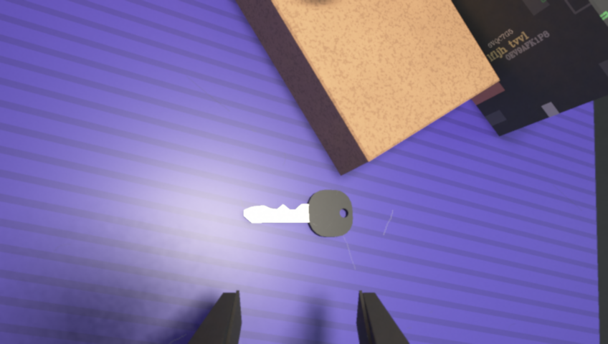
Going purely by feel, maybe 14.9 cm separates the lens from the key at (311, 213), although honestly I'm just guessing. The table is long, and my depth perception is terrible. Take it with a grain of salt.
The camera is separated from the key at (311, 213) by 16.8 cm.
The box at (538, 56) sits 17 cm from the camera.
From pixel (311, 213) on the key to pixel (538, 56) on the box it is 11.7 cm.
